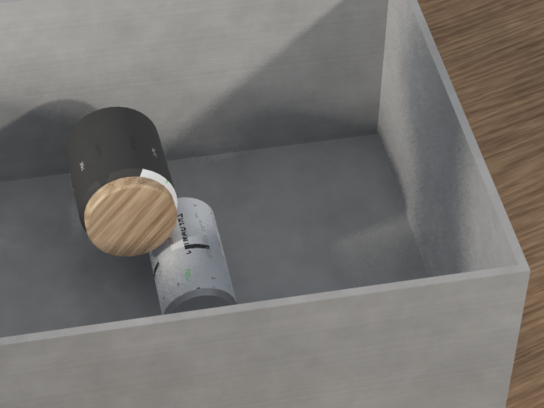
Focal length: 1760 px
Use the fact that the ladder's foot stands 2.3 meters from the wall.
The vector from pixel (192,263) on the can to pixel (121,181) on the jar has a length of 0.1 meters.
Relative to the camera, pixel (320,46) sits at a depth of 1.66 meters.
